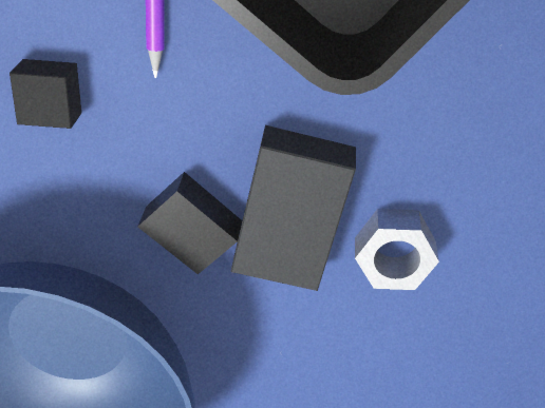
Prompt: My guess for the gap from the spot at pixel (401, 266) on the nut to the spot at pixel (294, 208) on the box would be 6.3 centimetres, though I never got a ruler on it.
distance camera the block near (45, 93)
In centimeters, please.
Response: 39 centimetres

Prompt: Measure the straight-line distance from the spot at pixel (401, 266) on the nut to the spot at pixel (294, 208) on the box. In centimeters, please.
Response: 7.5 centimetres

